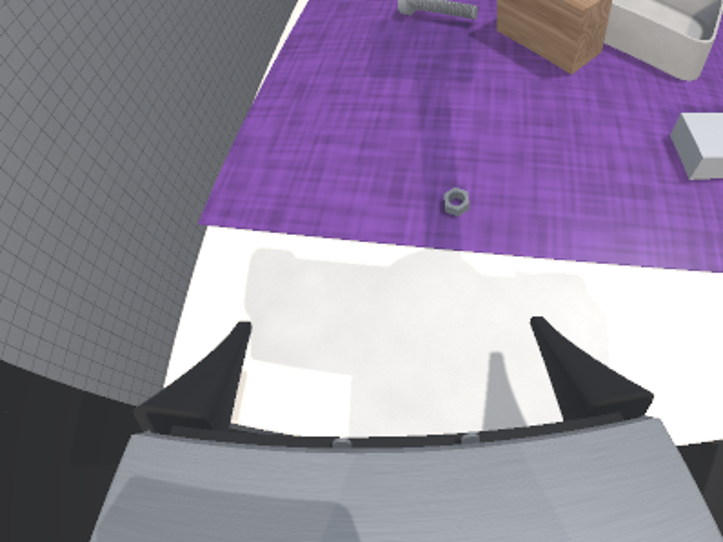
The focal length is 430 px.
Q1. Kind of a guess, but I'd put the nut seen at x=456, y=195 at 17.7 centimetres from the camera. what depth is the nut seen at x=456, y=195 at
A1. The nut seen at x=456, y=195 sits about 22.8 centimetres away.

